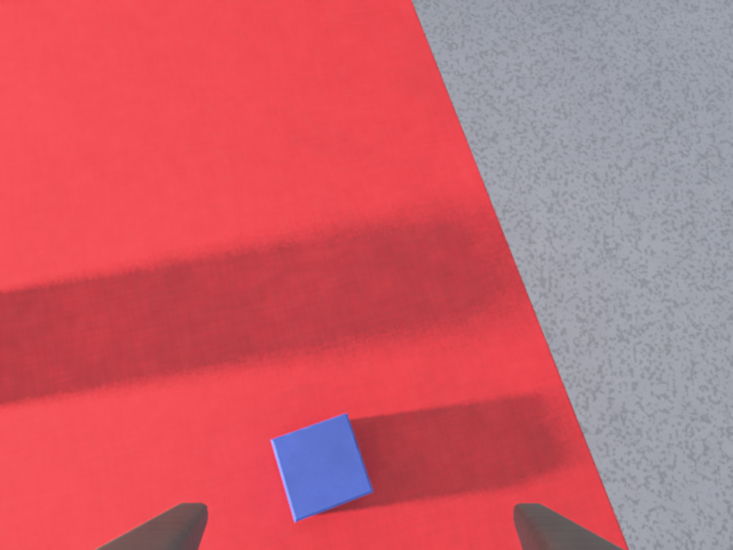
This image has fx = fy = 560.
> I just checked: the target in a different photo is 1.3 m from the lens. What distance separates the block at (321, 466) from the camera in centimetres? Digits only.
28.6
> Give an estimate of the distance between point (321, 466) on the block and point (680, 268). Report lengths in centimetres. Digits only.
130.7
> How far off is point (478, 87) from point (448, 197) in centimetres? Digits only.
116.9
